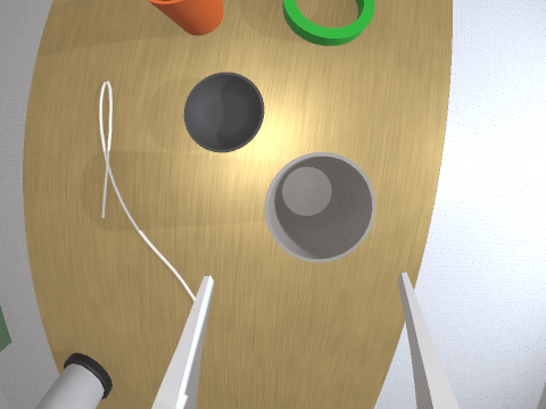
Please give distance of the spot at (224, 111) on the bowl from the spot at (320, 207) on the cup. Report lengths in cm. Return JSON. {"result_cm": 14.7}
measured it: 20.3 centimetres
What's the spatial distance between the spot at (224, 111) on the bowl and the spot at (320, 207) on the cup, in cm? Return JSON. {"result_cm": 20.3}
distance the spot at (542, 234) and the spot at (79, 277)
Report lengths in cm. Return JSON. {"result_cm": 251.3}
